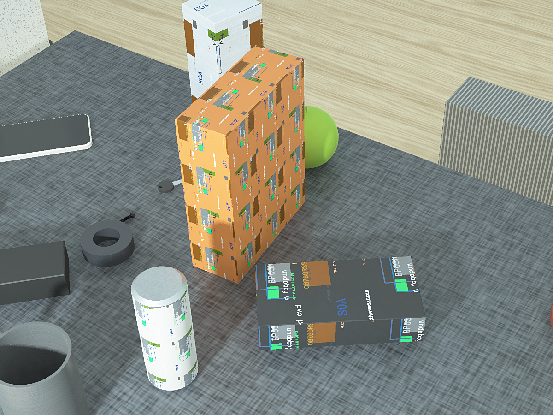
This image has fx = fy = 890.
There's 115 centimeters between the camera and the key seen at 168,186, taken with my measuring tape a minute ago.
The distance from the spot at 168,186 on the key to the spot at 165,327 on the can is 34.1 centimeters.
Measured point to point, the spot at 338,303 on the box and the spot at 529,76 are 213.1 centimeters apart.
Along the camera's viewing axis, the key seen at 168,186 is 115 centimeters out.
